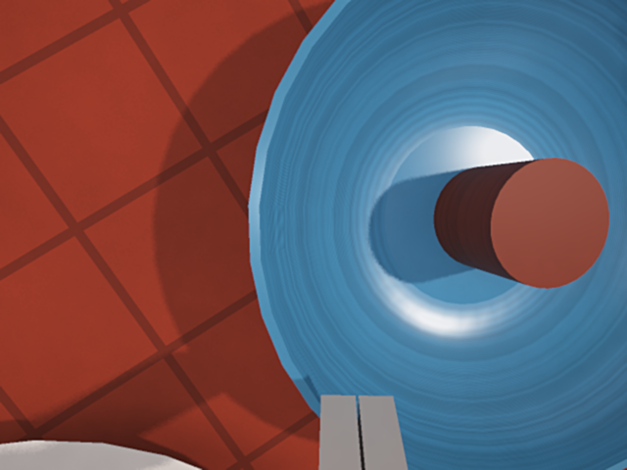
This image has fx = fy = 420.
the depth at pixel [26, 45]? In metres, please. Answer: Roughly 0.153 m.
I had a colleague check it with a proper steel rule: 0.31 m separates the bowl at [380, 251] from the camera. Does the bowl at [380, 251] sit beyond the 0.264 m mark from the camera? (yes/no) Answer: Yes.
